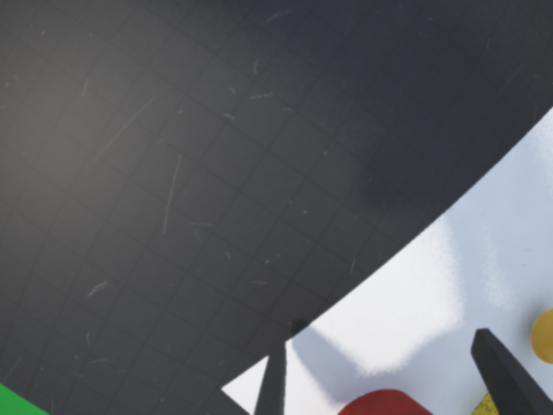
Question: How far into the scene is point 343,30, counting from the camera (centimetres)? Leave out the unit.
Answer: 16

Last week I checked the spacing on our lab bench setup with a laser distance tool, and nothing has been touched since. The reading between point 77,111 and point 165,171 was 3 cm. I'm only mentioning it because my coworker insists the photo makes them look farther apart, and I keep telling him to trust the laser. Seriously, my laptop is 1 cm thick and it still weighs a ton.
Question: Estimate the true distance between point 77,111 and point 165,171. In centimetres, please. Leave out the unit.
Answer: 3

